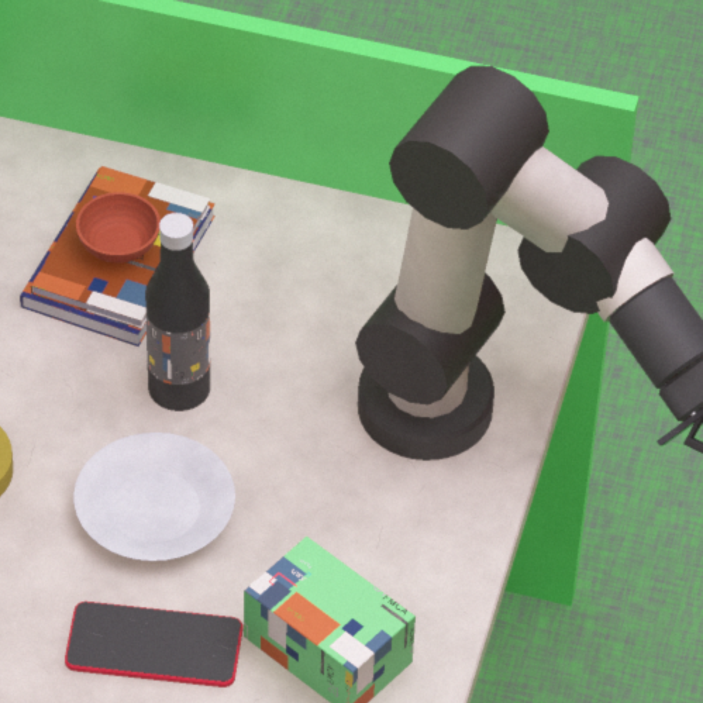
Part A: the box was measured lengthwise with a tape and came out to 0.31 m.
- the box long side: 0.31 m
